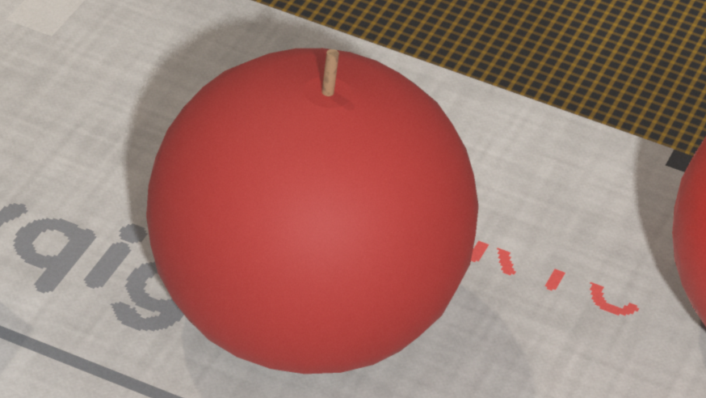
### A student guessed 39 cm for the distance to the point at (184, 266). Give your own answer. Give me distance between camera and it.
53 cm.

